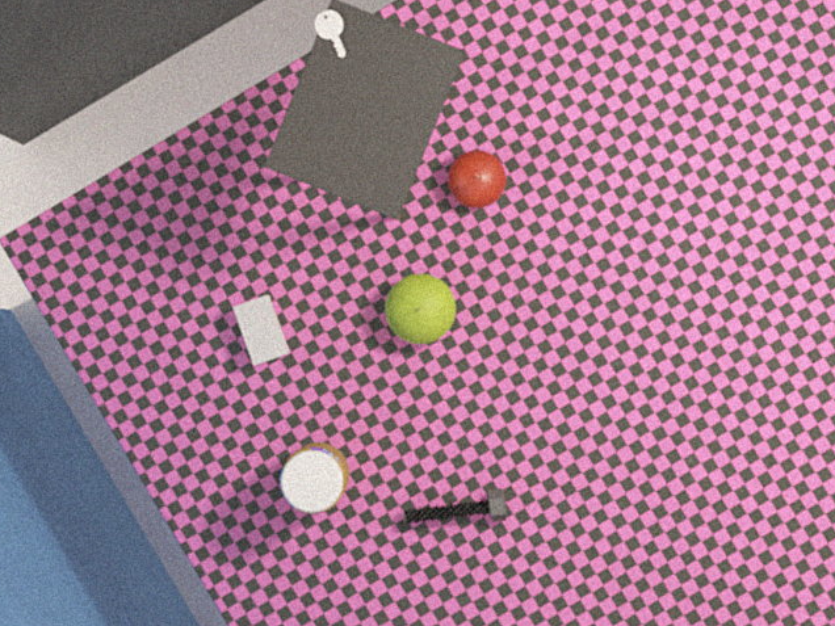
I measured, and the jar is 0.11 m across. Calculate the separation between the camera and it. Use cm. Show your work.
Physical size: about 11.0 cm, as given
Endpoints: (289, 503), (340, 452)
Size in pixels = sqrt((340 - 289)^2 + (503 - 452)^2) = 72 px
Focal length: about 1900 px
Distance = focal length * physical size / size in pixels = 1900 * 11.0 / 72 = 290.3 cm
